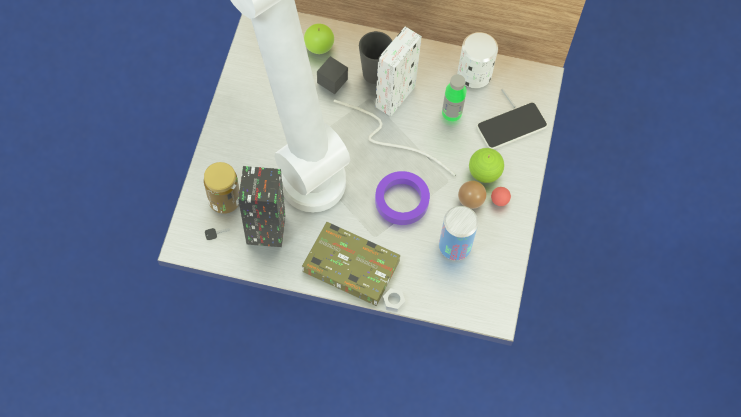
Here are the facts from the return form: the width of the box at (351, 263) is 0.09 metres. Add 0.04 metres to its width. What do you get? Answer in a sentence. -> It works out to 0.13 metres.
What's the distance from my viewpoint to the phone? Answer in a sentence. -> The camera sees the phone at a depth of 1.87 metres.
